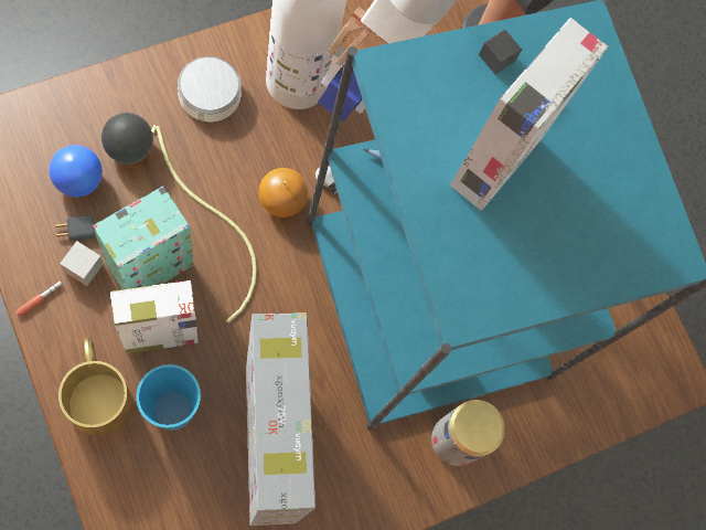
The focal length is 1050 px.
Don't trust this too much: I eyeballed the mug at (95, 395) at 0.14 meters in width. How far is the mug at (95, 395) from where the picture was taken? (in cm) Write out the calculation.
Real size: about 8.3 cm
Edge pixels: (65, 415), (117, 369)
Size in pixels = sqrt((117 - 65)^2 + (415 - 369)^2) = 69 px
Depth = focal length * real size / size in pixels = 1050 * 8.3 / 69 = 126.3 cm
